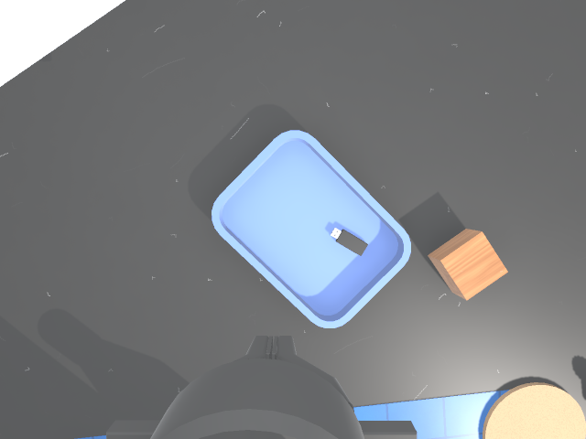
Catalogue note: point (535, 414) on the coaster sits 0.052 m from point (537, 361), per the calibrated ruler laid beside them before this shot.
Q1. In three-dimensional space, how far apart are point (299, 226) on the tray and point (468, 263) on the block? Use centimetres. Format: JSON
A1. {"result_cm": 15.1}

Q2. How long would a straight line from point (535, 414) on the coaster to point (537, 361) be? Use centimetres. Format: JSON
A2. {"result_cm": 5.2}

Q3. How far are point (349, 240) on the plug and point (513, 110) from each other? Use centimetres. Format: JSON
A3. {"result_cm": 19.3}

